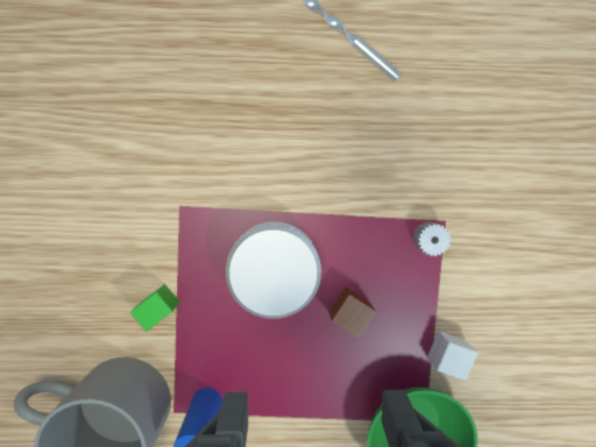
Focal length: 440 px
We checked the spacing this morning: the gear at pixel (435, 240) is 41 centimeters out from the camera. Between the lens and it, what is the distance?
41 centimeters.
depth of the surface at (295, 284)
38.9 centimeters.
